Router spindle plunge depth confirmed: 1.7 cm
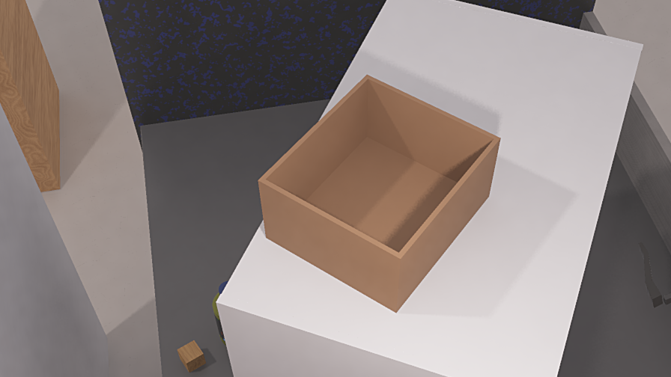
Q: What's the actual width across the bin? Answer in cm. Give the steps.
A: Distance ≈ 80.2 cm
Edge pixels: (300, 139), (460, 232)
Size in the image = sqrt((460 - 300)^2 + (232 - 139)^2) = 185 px
Focal length ≈ 840 px
Physical size = distance * size in the image / focal length = 80.2 * 185 / 840 = 17.7 cm
